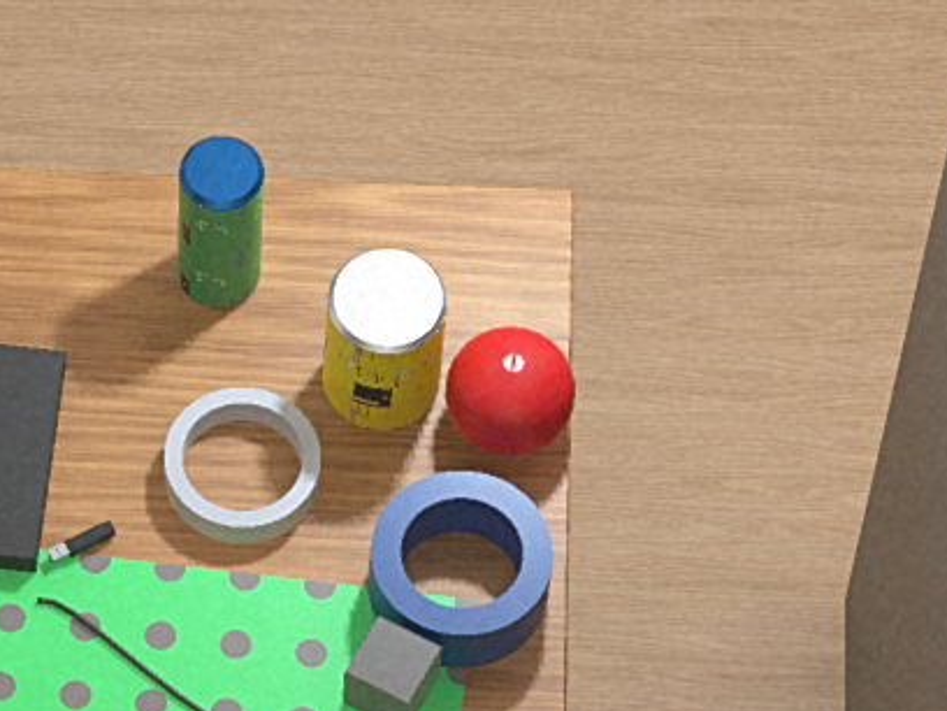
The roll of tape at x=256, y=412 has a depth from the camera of 4.14 m.
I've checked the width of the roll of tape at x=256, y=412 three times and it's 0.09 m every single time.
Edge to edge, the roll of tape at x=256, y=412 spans 0.09 m.
